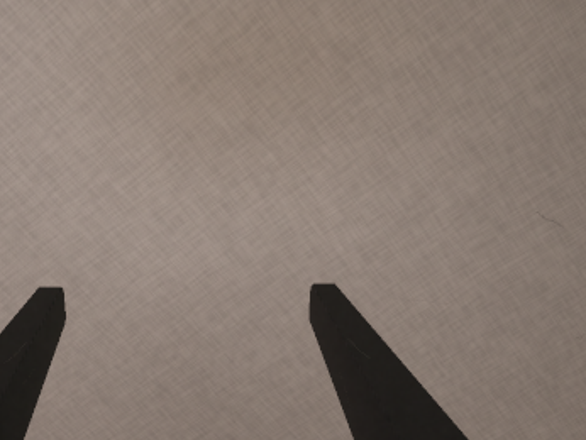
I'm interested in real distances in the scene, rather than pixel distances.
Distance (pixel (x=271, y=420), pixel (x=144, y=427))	8 centimetres
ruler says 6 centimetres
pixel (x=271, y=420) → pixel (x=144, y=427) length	6 centimetres
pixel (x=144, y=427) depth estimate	23 centimetres
